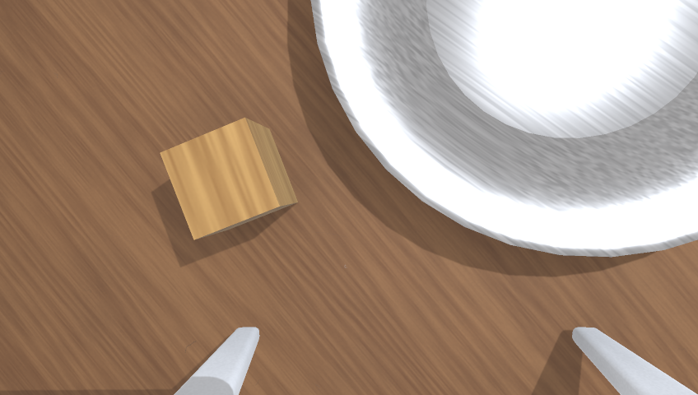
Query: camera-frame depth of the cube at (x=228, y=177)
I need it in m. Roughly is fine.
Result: 0.13 meters
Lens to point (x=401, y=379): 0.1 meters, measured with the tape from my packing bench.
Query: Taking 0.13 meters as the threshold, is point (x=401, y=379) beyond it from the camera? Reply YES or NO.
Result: NO
